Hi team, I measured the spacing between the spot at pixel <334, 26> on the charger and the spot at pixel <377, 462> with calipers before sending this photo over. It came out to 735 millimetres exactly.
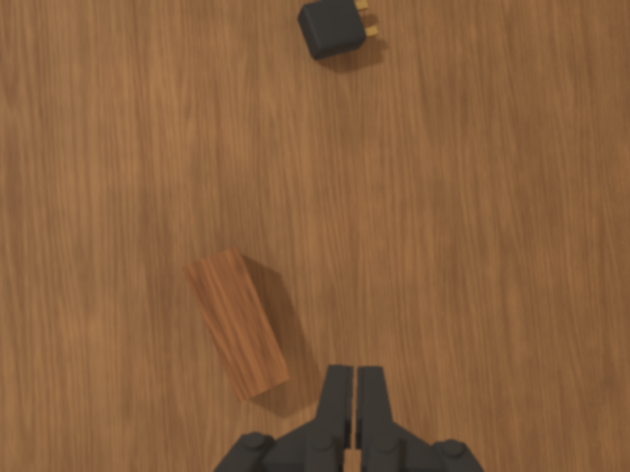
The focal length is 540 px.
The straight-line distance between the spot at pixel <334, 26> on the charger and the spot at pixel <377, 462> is 735 millimetres.
